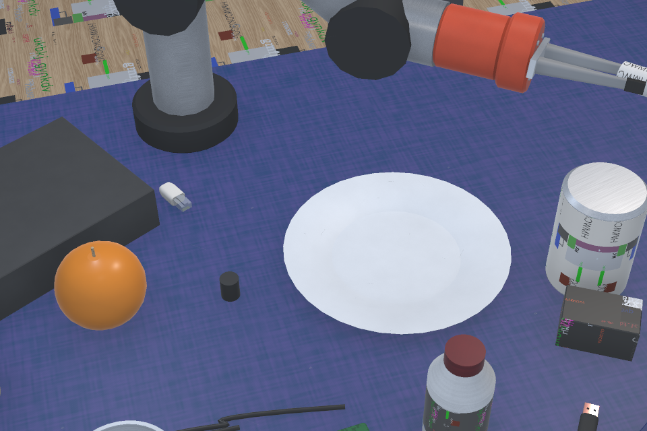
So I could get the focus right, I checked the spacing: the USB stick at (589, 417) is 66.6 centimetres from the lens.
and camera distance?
66.6 centimetres
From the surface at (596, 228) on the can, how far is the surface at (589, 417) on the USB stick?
12.6 centimetres
